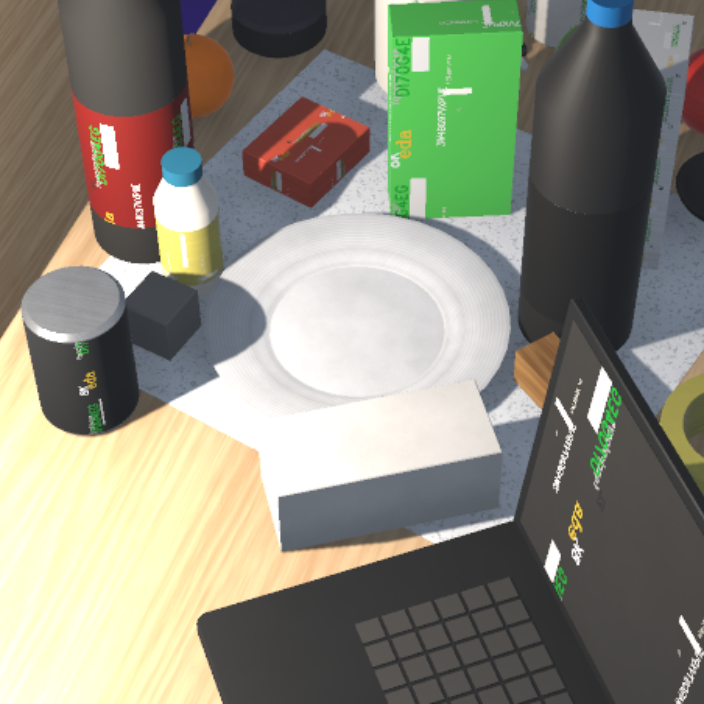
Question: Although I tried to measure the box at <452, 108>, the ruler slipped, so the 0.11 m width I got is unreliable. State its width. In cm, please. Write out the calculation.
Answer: Depth ≈ 143.6 cm
Edges: (388, 109), (516, 109)
Size in pixels = 516 − 388 = 128 px
Focal length ≈ 1880 px
Physical size = depth × size in pixels / focal length = 143.6 × 128 / 1880 = 9.8 cm
